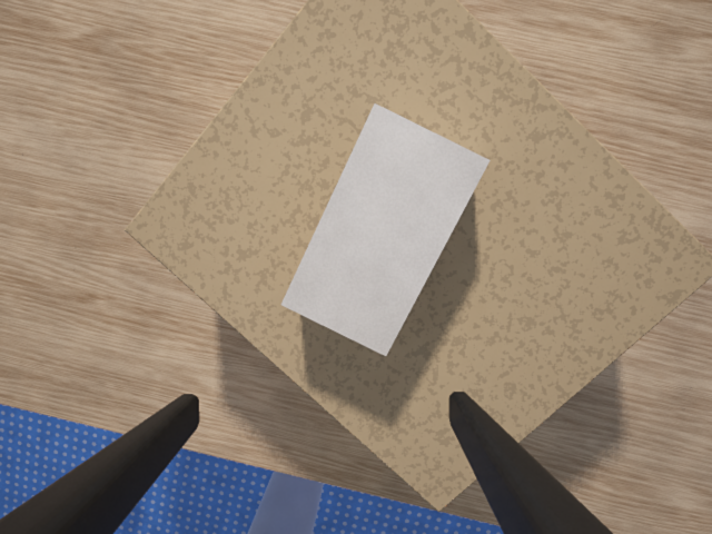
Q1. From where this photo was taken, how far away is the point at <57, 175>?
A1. 27.8 centimetres

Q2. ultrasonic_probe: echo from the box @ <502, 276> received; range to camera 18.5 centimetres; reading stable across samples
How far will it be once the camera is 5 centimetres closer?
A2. 13.5 centimetres

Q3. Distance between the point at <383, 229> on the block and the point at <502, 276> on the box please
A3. 6.4 centimetres

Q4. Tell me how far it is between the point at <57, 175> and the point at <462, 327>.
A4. 28.5 centimetres

